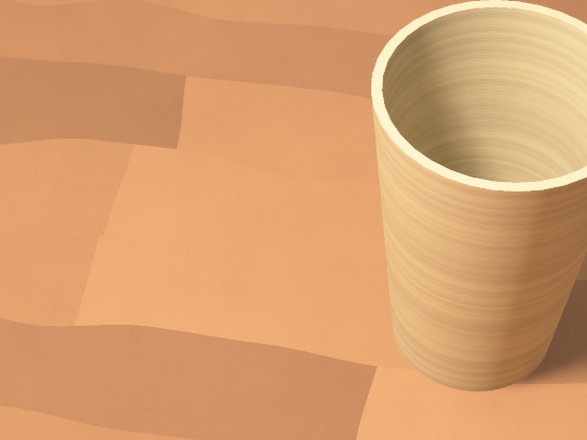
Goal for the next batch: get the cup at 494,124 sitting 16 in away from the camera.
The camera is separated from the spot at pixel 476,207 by 16.9 in.
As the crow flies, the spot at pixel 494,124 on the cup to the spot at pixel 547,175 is 0.9 in.
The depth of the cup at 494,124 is 19.6 in.
